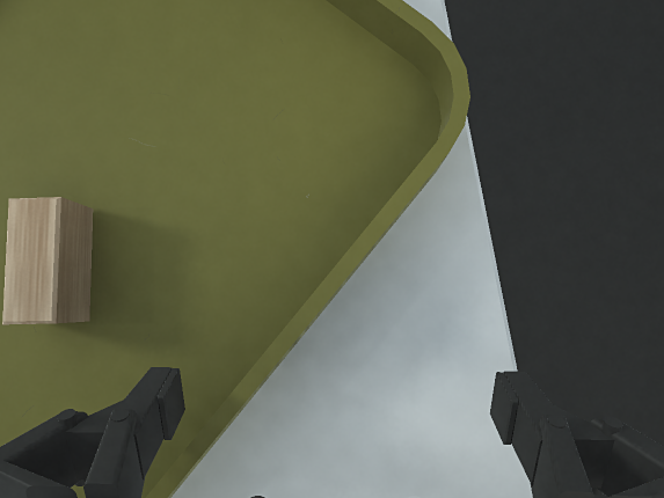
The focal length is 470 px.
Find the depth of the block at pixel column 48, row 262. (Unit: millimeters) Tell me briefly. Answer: The camera is 160 millimeters from the block at pixel column 48, row 262.
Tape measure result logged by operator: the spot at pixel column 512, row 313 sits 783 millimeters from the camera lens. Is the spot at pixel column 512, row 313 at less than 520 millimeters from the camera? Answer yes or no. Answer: No
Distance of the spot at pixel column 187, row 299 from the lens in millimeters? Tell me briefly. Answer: 172 millimeters.
